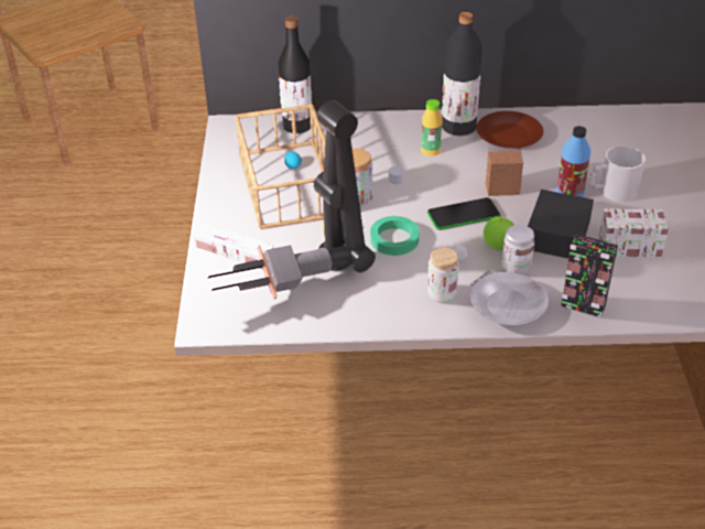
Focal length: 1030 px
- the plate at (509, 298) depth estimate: 2.14 m
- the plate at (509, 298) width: 0.16 m
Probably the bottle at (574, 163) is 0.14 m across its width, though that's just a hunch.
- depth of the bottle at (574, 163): 2.32 m
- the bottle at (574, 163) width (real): 0.06 m
